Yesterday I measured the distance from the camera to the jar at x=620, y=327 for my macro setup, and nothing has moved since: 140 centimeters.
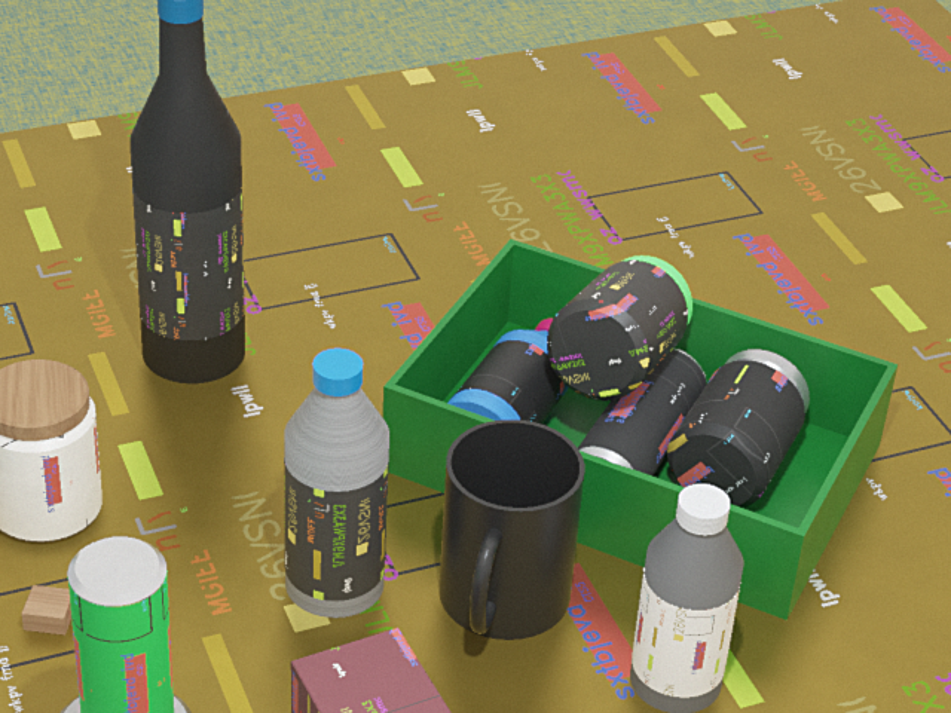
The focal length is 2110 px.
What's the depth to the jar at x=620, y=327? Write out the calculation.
Distance = 140.0 cm, as given
So the depth is 140.0 cm.
